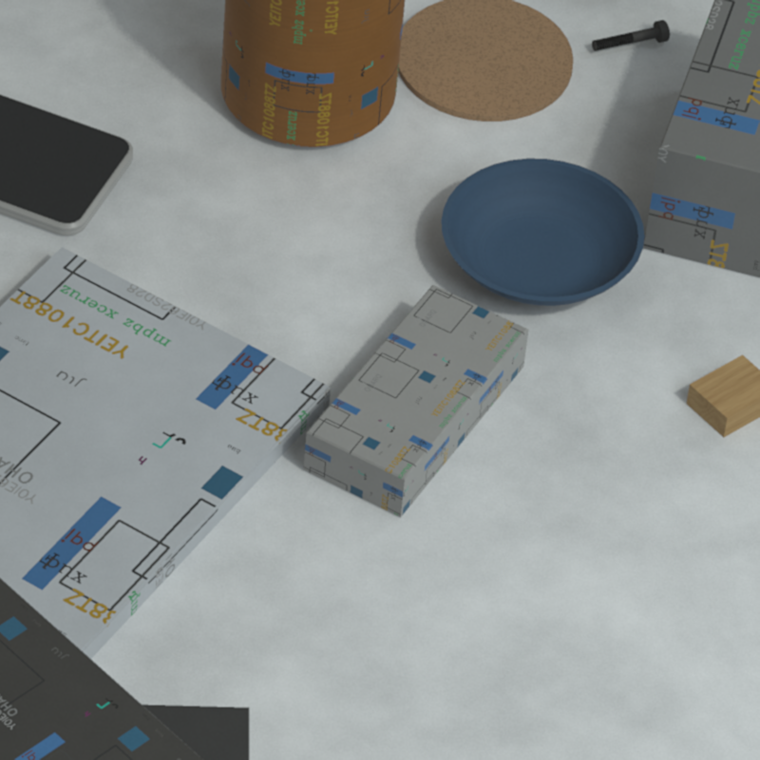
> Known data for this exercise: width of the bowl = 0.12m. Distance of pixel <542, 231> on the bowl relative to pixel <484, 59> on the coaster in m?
0.15m
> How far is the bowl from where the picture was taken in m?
2.6m
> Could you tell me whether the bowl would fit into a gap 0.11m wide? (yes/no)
No
